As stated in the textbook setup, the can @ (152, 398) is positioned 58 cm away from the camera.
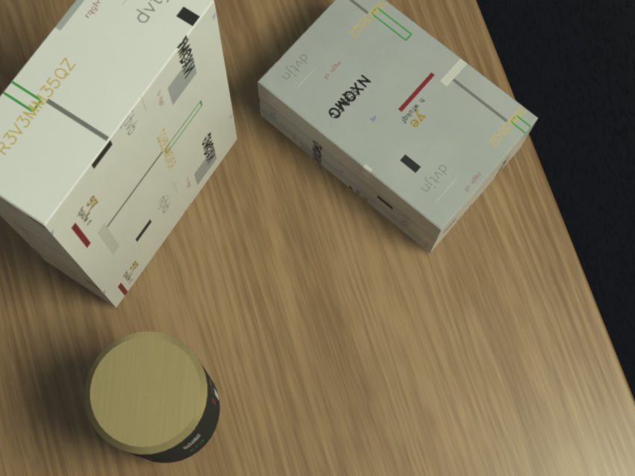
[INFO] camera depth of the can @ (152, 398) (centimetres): 58
